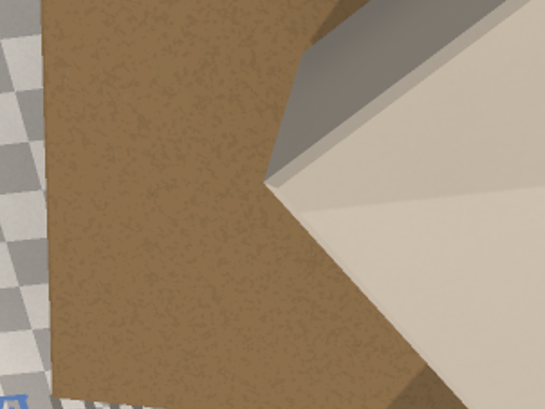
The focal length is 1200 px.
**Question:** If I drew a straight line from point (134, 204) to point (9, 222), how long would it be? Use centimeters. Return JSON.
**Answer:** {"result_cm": 4}

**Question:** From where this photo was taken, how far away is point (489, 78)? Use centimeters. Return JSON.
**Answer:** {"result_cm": 14}

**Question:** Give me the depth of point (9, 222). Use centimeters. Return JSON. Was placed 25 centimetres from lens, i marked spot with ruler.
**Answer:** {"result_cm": 25}

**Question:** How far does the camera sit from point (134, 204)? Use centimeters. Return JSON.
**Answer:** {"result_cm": 22}

